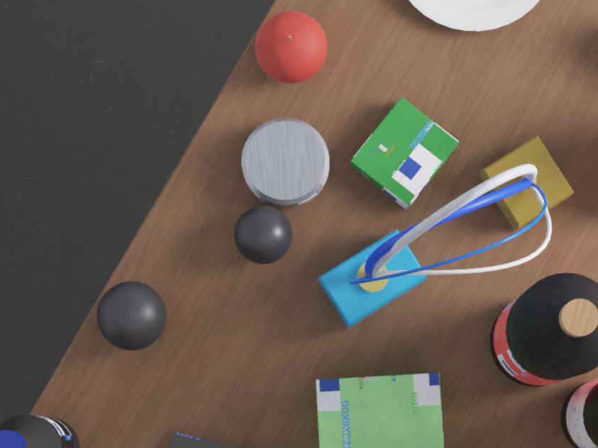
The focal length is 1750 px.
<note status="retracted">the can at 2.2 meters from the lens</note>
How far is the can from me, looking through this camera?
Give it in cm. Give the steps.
Physical size ≈ 8.4 cm
Opposite edges: (241, 163), (329, 163)
Size in the image = 329 − 241 = 88 px
Depth = focal length × physical size ÷ size in the image = 1750 × 8.4 ÷ 88 = 167.0 cm
